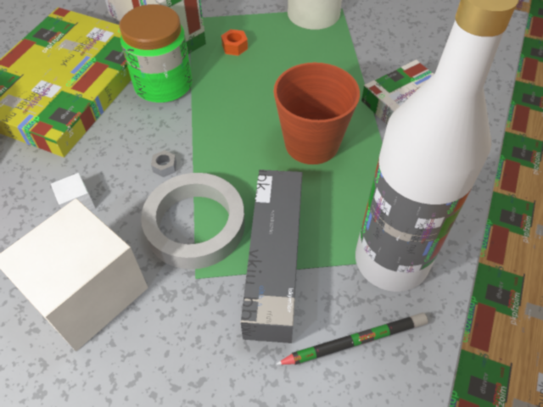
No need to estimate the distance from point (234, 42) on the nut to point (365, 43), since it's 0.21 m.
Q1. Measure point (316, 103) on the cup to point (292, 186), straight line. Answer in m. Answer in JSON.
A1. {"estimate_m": 0.151}

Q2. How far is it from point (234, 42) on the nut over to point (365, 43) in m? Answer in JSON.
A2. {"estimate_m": 0.21}

